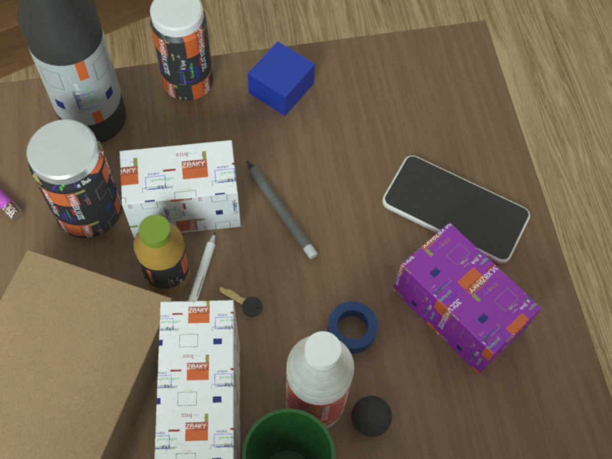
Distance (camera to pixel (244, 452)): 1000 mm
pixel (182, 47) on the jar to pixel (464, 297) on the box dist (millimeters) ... 536
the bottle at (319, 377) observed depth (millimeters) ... 994
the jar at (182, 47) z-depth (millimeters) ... 1255
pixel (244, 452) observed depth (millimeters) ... 1000
